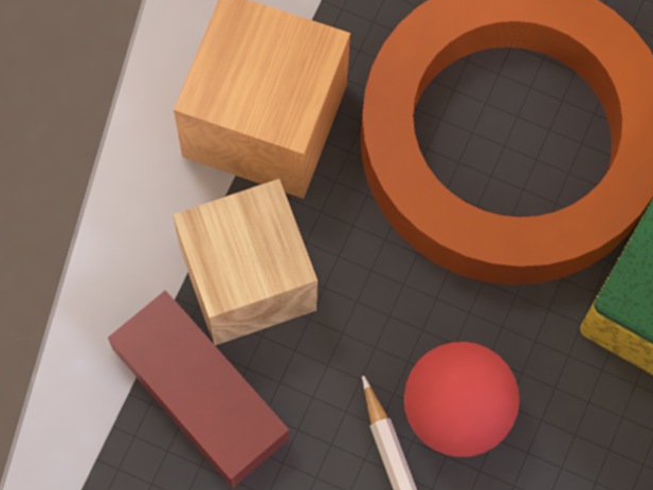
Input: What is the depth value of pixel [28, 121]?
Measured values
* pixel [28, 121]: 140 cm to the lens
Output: 140 cm
